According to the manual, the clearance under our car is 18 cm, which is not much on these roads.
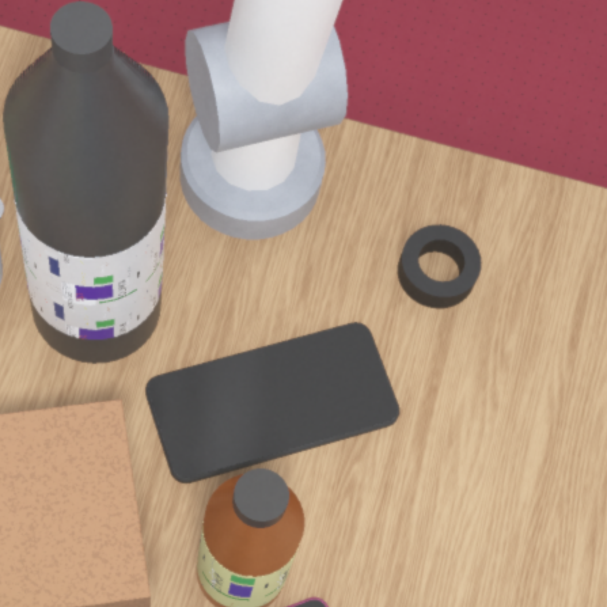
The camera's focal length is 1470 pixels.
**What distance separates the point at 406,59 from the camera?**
The camera is 225.3 cm from the point at 406,59.

